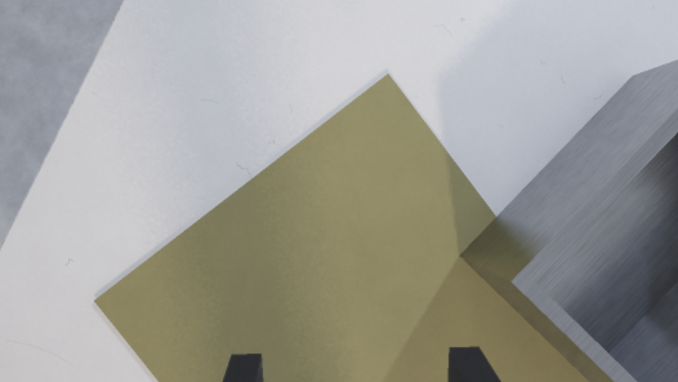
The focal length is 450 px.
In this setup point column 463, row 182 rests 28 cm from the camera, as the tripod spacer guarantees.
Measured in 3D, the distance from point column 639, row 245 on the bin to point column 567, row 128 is 8.4 cm.
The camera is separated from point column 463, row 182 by 28 cm.
